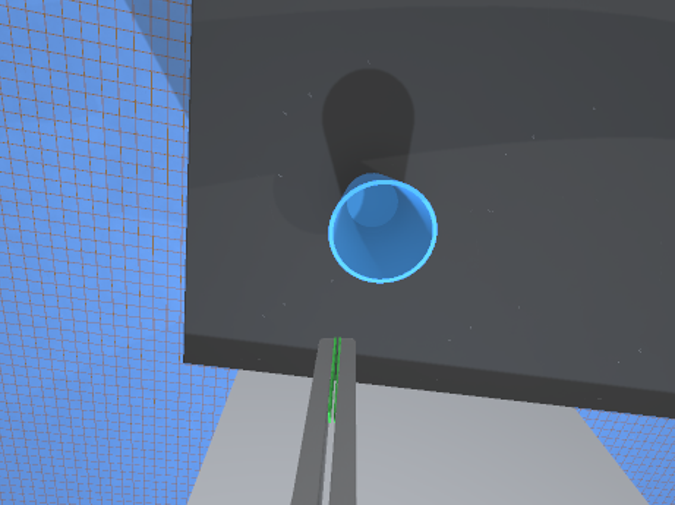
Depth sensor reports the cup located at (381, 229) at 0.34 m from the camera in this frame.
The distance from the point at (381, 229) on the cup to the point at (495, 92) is 0.15 m.
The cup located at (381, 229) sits 0.34 m from the camera.
